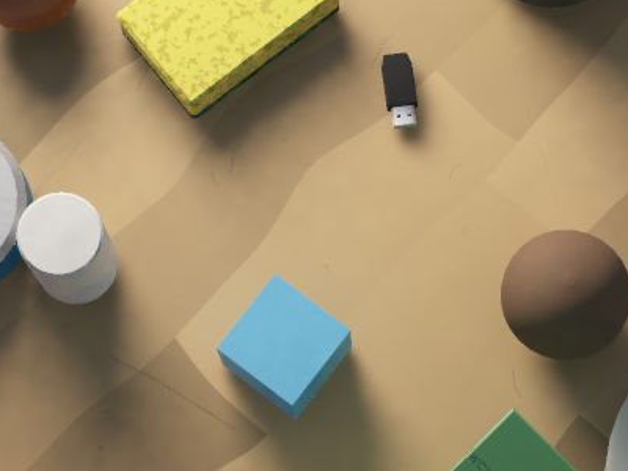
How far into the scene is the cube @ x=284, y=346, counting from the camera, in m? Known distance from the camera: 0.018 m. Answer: I think there's been a mix-up: it looks like 1.148 m, not 0.018 m.
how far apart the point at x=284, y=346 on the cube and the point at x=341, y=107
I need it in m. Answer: 0.14 m.
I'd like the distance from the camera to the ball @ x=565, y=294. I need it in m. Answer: 1.132 m.
